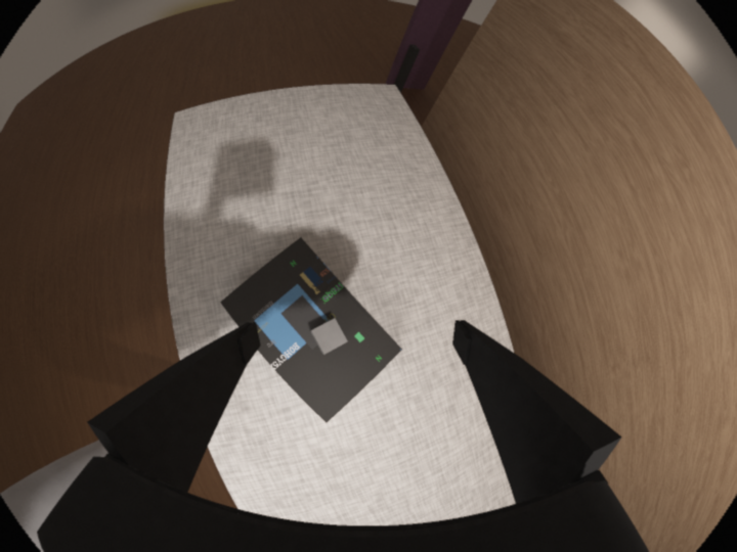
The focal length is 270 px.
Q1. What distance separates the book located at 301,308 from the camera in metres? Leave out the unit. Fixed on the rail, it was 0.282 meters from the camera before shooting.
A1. 0.282

